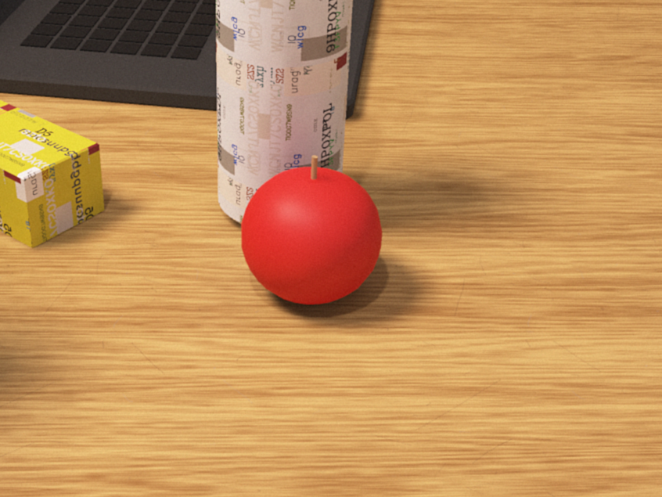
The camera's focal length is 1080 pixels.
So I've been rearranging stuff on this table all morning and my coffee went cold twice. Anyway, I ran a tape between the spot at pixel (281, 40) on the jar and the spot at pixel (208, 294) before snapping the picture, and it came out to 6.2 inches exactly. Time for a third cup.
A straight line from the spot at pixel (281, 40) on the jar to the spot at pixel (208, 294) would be 6.2 inches long.
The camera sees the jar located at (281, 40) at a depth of 24.7 inches.
